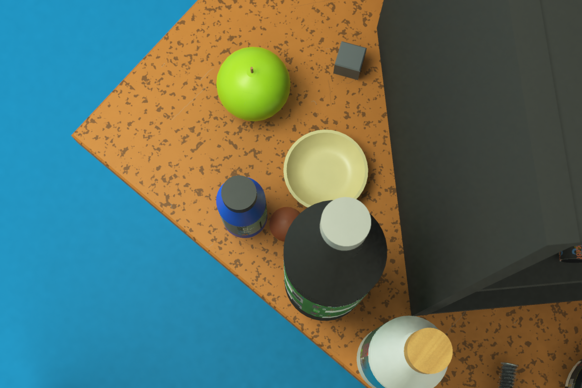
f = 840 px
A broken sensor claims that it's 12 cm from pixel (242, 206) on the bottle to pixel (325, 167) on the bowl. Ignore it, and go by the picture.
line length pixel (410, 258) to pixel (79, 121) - 104 cm
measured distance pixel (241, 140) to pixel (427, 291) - 25 cm
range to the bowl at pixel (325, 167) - 81 cm
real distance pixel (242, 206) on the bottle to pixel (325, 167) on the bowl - 14 cm
